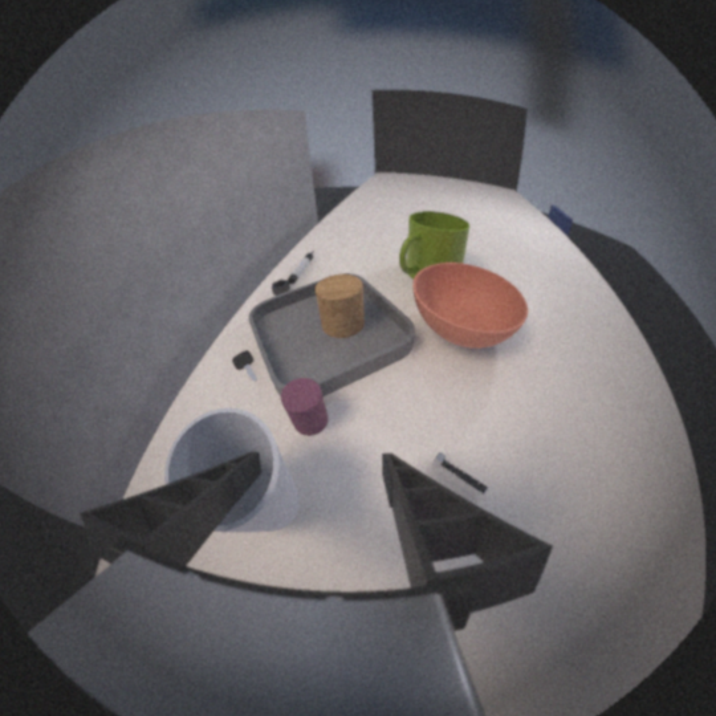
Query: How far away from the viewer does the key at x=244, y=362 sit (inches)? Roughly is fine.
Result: 11 inches
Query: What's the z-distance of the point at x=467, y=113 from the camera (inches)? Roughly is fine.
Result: 31 inches
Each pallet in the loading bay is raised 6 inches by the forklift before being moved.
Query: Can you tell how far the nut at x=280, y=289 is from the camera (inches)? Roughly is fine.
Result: 15 inches
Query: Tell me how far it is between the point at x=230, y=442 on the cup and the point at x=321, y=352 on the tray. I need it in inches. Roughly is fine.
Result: 6 inches
